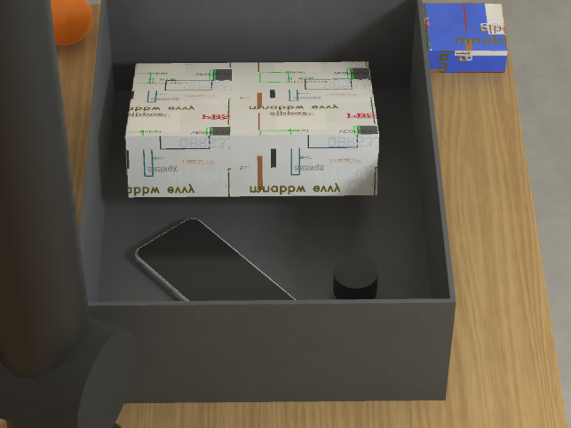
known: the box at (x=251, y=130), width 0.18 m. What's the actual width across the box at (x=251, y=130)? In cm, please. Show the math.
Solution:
Real span ≈ 18.0 cm, as given
No estimate is needed, so the answer is 18.0 cm.
